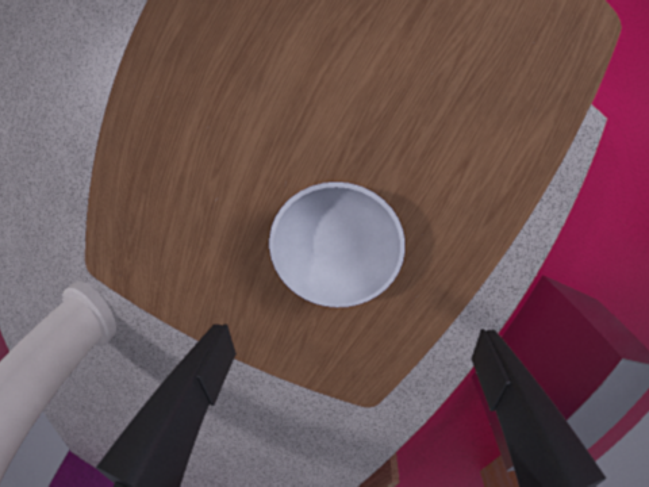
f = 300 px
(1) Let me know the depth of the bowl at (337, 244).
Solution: 24 cm
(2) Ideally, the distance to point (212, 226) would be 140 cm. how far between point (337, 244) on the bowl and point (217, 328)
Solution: 14 cm
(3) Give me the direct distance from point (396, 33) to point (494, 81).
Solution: 8.3 cm
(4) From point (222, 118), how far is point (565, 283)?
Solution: 156.5 cm
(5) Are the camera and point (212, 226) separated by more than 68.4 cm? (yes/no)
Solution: no
